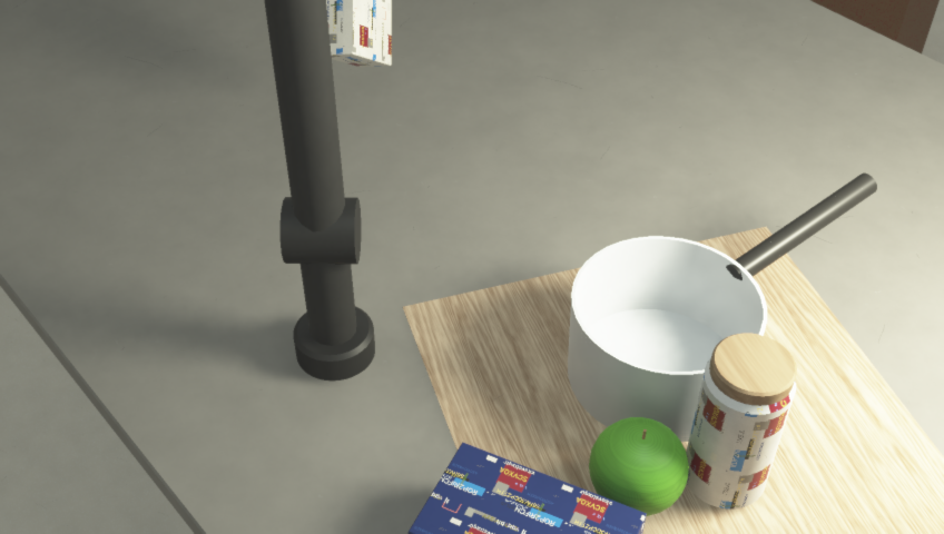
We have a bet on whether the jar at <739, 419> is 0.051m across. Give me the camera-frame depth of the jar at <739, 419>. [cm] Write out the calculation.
True size: about 6.8 cm
Edge pixels: (695, 408), (782, 433)
Apparent size = sqrt((782 - 695)^2 + (433 - 408)^2) = 91 px
Focal length: about 1110 px
Distance from the camera = focal length * true size / apparent size = 1110 * 6.8 / 91 = 82.9 cm
